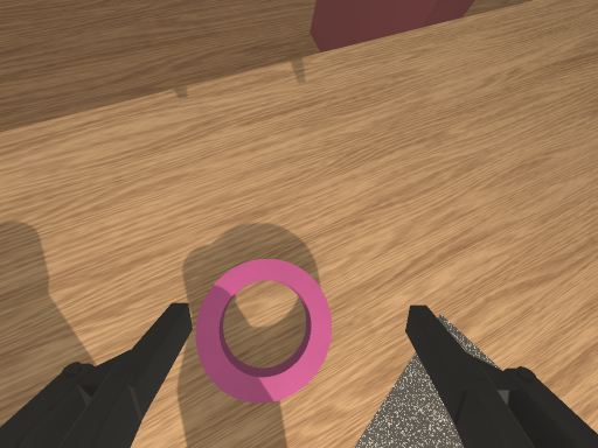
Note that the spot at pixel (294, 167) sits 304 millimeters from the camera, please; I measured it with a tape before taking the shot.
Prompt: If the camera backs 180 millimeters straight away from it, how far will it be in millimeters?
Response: That would be 484 millimeters.

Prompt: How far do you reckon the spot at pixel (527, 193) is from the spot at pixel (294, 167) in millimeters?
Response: I get 320 millimeters.

